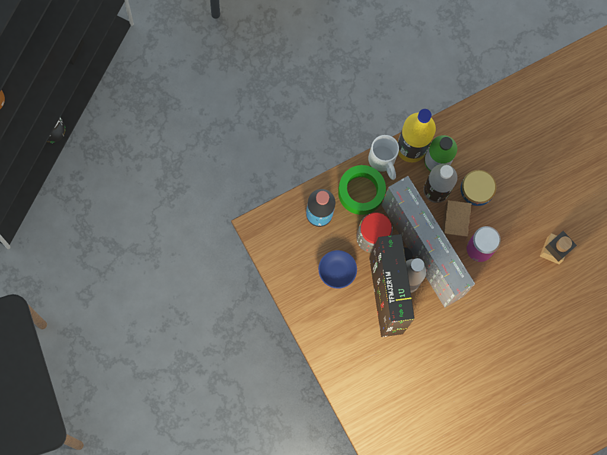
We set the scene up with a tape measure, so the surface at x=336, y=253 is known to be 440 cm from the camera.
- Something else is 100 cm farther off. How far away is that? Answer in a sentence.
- It works out to 540 cm.
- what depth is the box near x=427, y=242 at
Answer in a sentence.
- The range from the camera to the box near x=427, y=242 is 420 cm.
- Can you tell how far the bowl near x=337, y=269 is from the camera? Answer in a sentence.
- Measured from the camera, the bowl near x=337, y=269 is 441 cm away.
